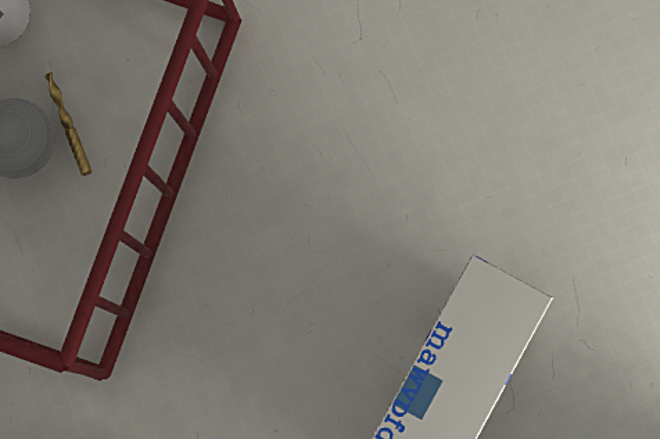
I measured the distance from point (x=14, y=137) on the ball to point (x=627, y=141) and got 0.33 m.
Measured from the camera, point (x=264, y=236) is 1.06 m away.
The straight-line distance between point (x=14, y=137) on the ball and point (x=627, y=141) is 0.33 m.
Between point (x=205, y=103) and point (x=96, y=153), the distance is 0.07 m.
